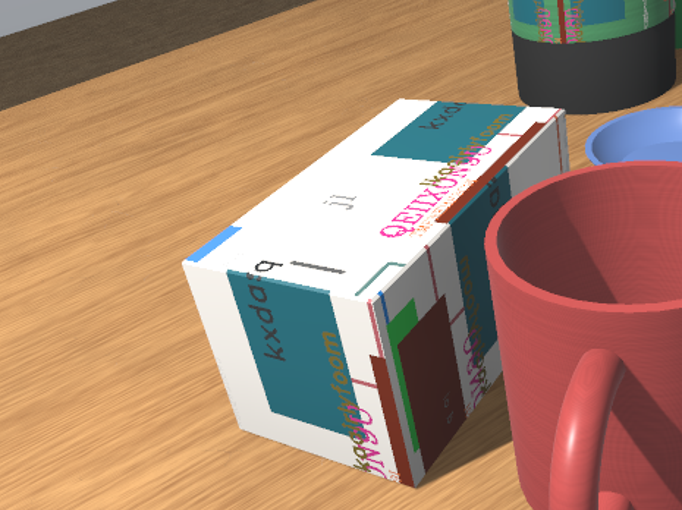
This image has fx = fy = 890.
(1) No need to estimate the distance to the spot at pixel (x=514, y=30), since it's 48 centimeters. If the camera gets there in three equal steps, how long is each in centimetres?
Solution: 16 centimeters
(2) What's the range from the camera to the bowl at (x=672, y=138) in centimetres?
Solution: 41.1 centimeters
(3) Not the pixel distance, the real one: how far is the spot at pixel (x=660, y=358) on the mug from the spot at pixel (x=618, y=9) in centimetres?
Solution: 29.4 centimeters
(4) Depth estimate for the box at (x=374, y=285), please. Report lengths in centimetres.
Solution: 23.5 centimeters
